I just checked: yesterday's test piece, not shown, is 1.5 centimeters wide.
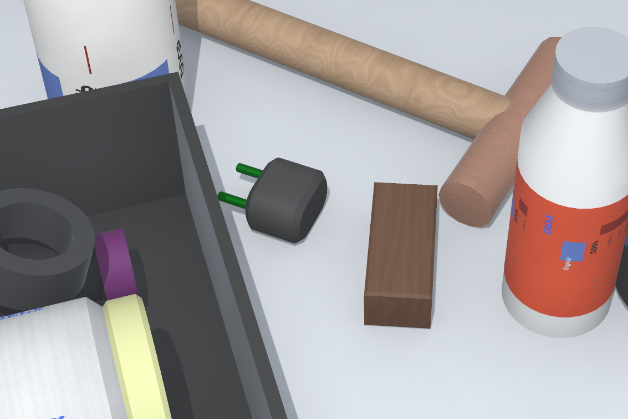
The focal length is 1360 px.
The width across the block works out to 2.8 centimeters.
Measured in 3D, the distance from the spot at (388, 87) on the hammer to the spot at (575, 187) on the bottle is 16.8 centimeters.
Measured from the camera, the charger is 60.4 centimeters away.
